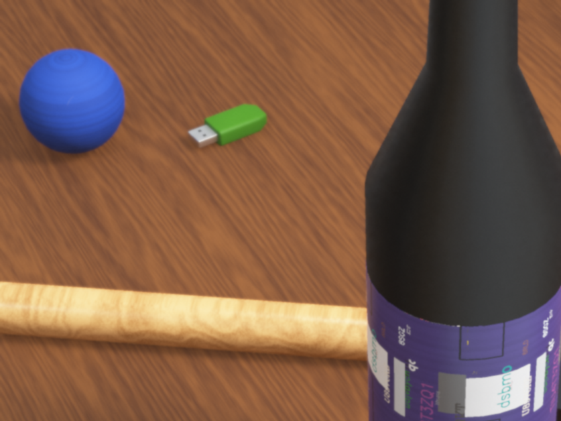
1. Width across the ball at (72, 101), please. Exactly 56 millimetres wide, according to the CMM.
56 millimetres
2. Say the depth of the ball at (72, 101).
~955 millimetres
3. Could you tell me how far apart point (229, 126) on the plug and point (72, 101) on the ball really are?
~90 millimetres
